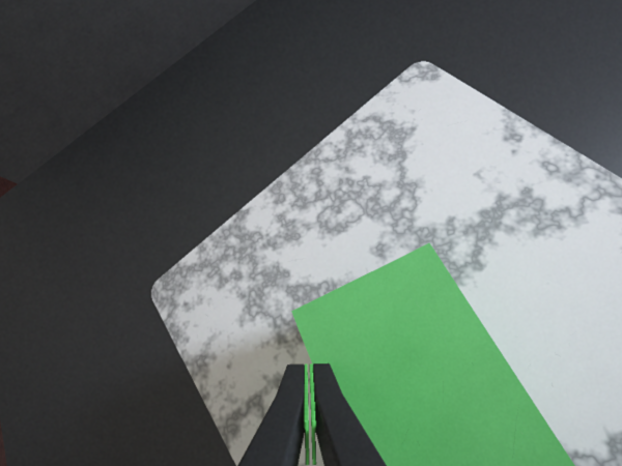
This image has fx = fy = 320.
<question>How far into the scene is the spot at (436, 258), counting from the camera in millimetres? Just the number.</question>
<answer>121</answer>
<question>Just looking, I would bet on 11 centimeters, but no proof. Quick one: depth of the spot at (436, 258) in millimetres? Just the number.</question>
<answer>121</answer>
